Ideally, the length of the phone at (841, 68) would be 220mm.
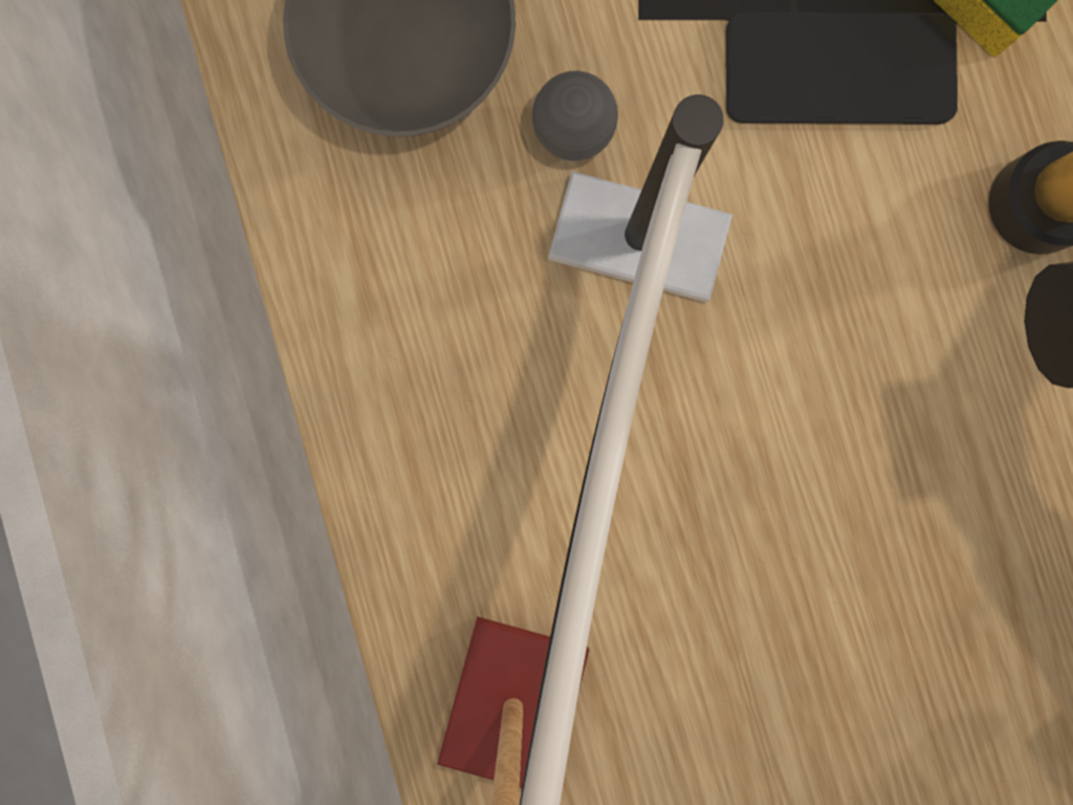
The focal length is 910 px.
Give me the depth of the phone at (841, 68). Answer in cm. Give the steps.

Real size ≈ 15.7 cm
Edge pixels: (726, 67), (956, 69)
Size in pixels = √((956 − 726)² + (69 − 67)²) = 230 px
Distance from the camera = focal length × real size ÷ size in pixels = 910 × 15.7 ÷ 230 = 62.1 cm
